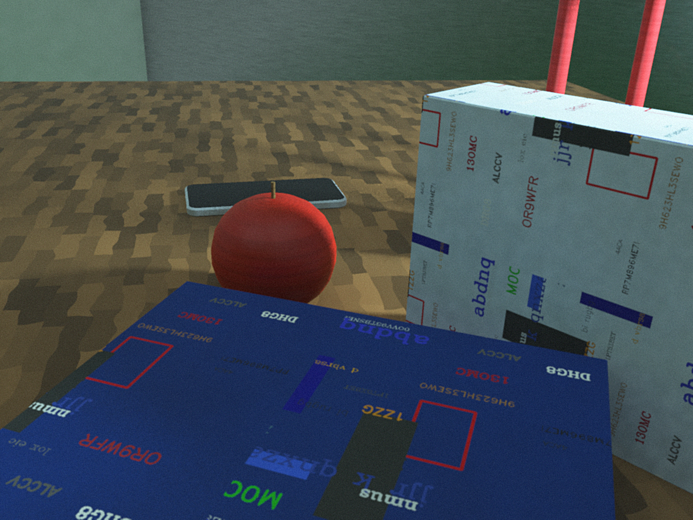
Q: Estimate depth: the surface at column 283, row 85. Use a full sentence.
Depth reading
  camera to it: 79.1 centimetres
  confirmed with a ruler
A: The depth of the surface at column 283, row 85 is 79.1 centimetres.
